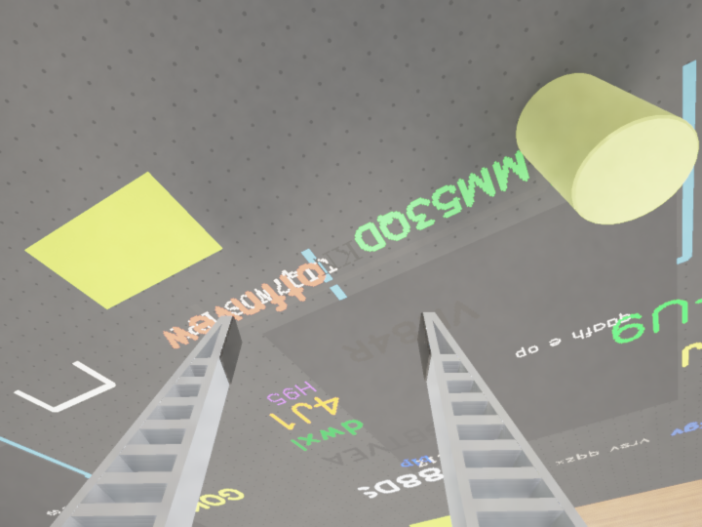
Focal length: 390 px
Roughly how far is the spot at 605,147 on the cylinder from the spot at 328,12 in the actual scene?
About 8.3 cm
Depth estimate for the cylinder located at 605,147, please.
About 9.7 cm
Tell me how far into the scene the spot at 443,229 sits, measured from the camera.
About 16.1 cm
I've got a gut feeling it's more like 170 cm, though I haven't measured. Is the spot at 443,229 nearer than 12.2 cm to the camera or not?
No
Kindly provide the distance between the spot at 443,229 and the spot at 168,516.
About 12.9 cm
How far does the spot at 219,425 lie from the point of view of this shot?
About 24.8 cm
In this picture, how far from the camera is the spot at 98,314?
About 18.2 cm
